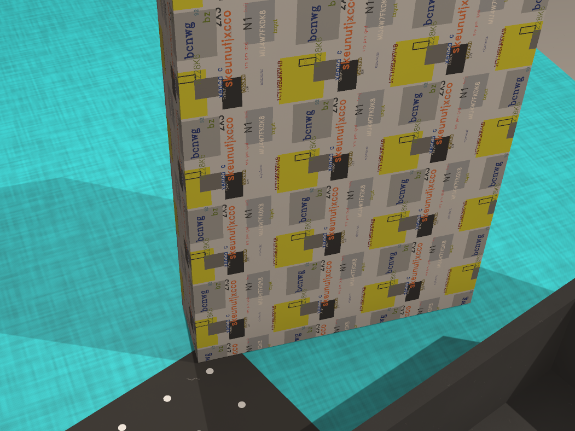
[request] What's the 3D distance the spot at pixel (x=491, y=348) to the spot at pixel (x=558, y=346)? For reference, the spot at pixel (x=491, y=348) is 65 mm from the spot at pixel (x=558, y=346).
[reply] 65 mm
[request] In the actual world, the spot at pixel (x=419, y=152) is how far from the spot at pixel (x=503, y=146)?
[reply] 42 mm
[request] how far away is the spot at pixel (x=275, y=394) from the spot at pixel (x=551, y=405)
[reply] 132 mm
